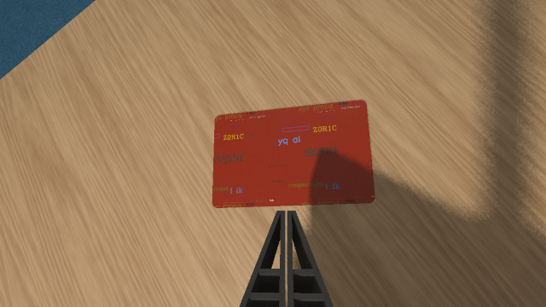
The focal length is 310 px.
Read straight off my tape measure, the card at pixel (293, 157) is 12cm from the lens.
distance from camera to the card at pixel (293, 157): 12cm
